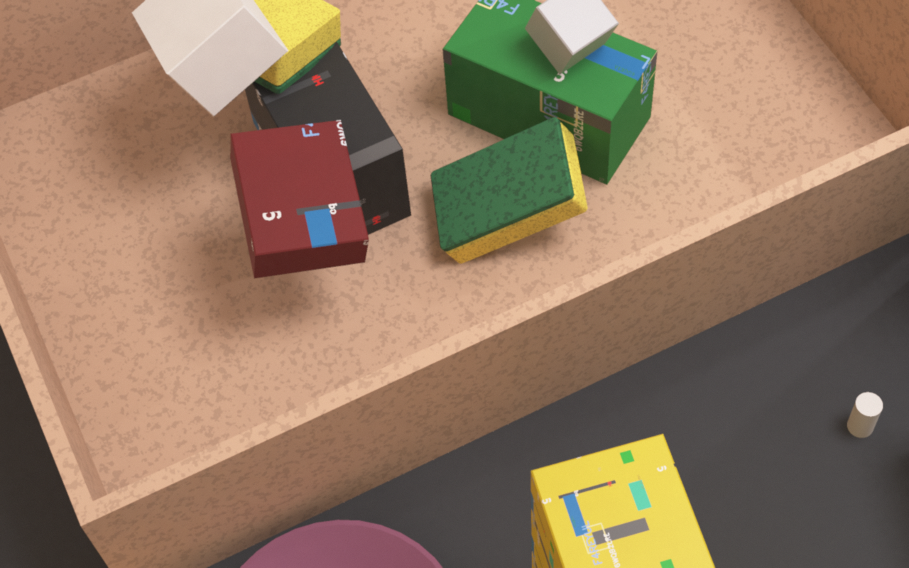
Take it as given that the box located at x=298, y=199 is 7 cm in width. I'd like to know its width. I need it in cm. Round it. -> 7 cm
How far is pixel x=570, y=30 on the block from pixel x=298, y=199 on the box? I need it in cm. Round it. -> 20 cm
